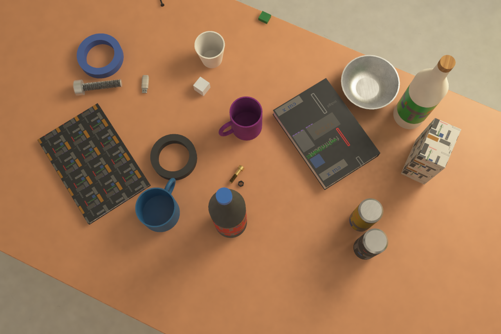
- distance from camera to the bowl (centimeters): 144.6
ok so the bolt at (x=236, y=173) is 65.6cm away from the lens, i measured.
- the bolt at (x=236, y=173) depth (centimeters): 65.6
